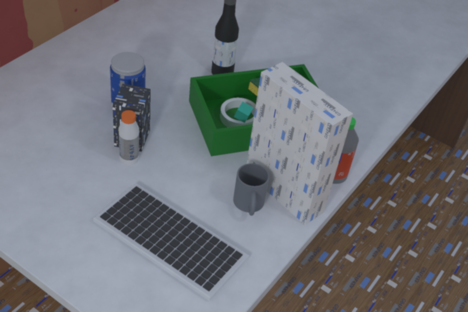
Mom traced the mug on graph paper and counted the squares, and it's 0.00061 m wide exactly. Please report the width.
It looks closer to 0.07 m, so I'd double-check that 0.00061 m.
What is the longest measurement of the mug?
about 0.1 m
